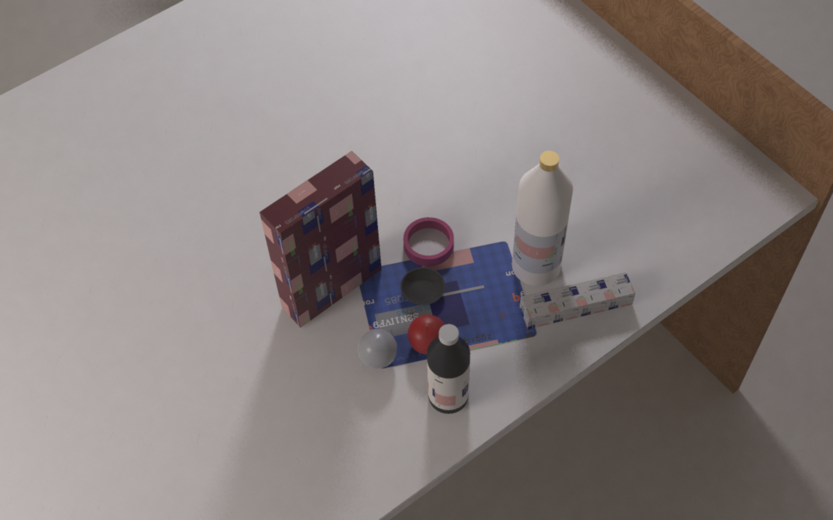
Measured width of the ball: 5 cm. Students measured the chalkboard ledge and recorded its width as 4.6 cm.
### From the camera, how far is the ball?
Around 149 cm.

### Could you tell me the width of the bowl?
Around 6 cm.

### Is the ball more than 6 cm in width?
No.

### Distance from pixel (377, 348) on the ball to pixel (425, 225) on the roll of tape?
Around 23 cm.

